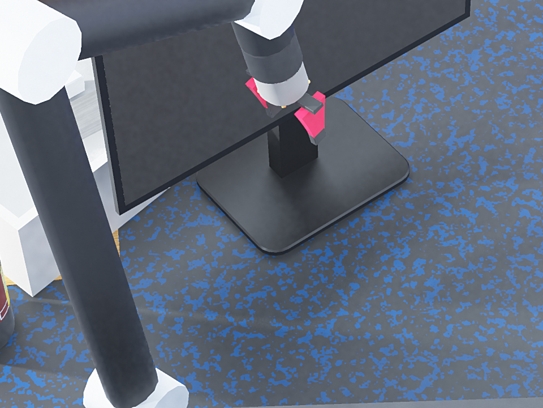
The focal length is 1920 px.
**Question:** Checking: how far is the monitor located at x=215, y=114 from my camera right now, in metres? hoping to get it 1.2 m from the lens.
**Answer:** 2.12 m.

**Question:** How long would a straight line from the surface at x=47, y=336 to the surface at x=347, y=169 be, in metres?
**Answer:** 0.41 m.

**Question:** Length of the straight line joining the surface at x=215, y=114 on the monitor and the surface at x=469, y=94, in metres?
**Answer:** 0.41 m.

